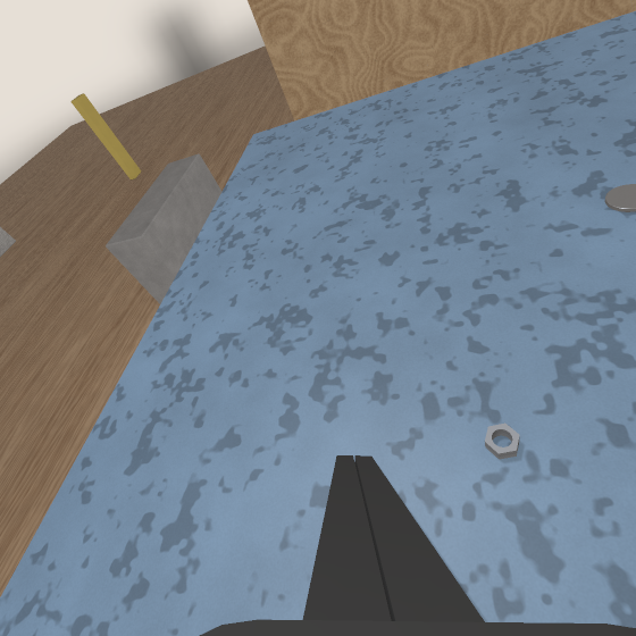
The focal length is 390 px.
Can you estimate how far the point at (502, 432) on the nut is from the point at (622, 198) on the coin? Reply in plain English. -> Around 13.2 centimetres.
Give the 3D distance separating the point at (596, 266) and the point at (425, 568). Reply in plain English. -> roughly 15.1 centimetres
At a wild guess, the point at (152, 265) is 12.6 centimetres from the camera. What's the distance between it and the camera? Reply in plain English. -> Looks like 123.8 centimetres.
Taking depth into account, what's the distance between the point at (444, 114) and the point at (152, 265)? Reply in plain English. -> 112.5 centimetres or so.
